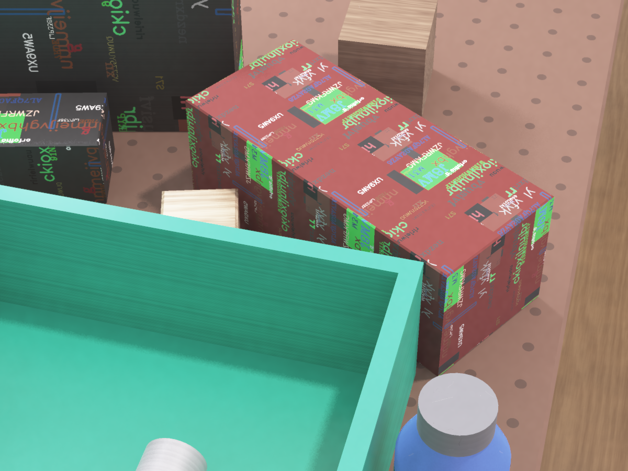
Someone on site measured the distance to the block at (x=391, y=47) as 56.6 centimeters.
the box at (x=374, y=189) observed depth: 47.7 centimeters
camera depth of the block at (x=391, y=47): 56.6 centimeters
